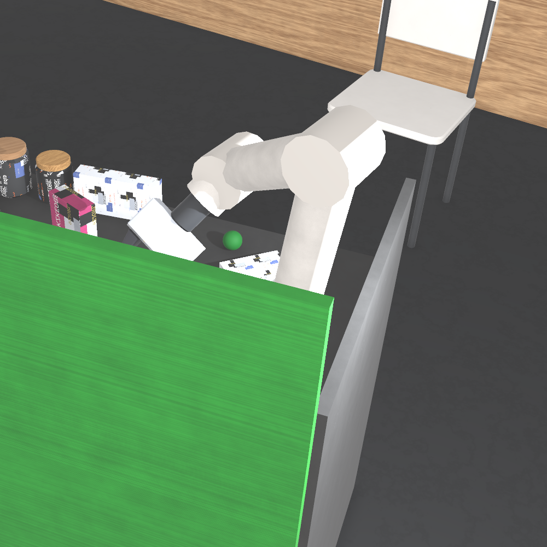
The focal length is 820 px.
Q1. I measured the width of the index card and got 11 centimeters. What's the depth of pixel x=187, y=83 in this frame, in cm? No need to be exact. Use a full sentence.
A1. Measured from the camera, pixel x=187, y=83 is 405 centimeters away.

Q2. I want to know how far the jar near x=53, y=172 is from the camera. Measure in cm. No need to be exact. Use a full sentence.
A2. The jar near x=53, y=172 sits 172 centimeters from the camera.

